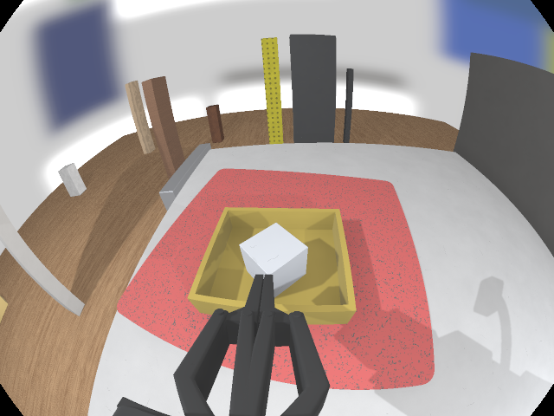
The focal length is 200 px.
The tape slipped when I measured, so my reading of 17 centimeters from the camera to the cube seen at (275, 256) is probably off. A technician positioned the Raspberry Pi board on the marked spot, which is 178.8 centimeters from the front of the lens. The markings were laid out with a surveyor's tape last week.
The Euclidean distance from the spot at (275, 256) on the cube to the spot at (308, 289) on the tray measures 5.7 centimeters.
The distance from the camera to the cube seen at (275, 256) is 17.8 centimeters.
